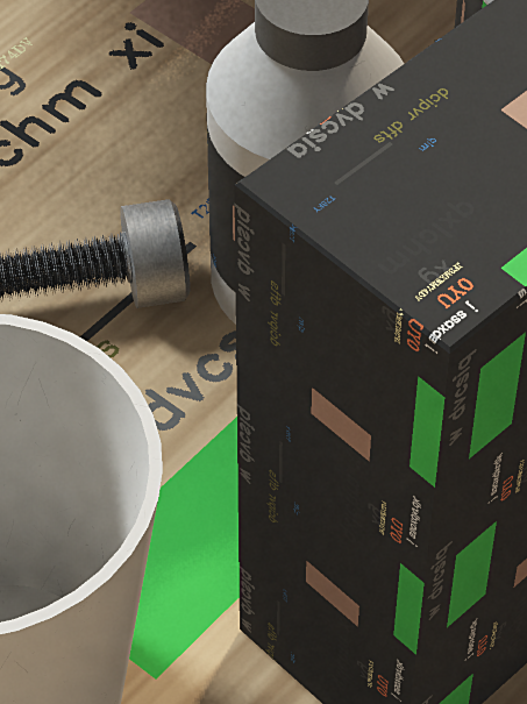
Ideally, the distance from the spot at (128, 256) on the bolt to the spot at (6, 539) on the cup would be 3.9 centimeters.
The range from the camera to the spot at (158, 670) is 61 centimeters.
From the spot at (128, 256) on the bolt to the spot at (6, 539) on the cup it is 10.4 centimeters.
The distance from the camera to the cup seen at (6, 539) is 60.9 centimeters.
